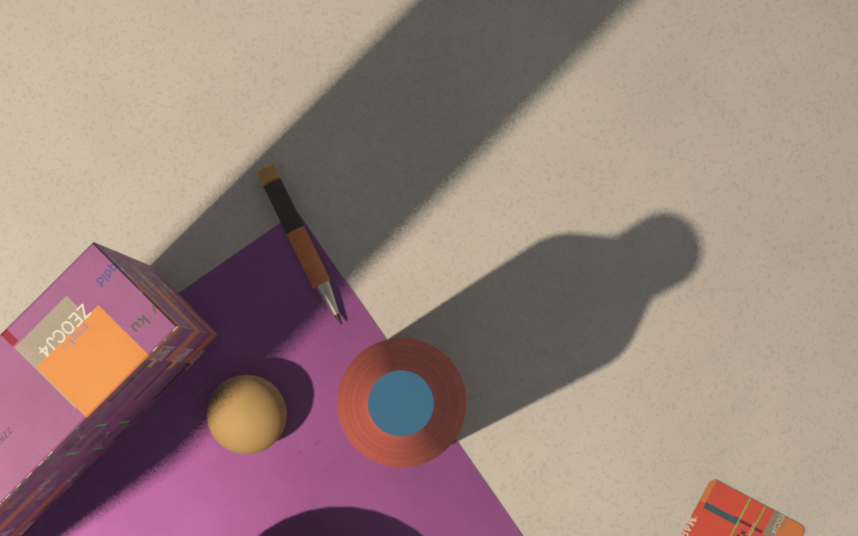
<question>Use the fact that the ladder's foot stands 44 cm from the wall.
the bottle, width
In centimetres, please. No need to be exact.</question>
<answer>6</answer>
